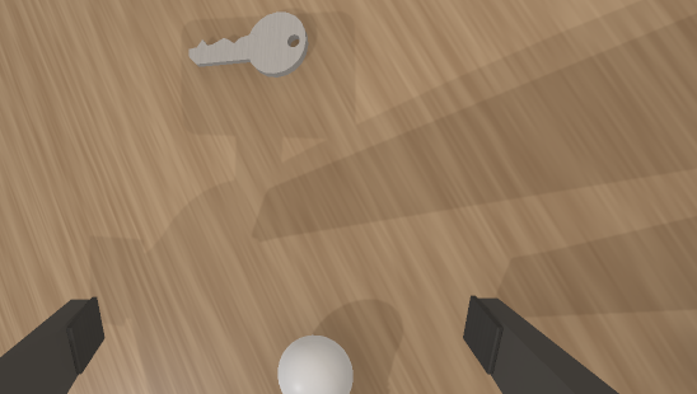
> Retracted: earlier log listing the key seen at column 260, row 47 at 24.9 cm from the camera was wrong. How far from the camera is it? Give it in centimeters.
~13.4 cm.
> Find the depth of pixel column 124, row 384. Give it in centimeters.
~13.2 cm.
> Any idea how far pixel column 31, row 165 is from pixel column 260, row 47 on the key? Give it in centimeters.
~10.6 cm.
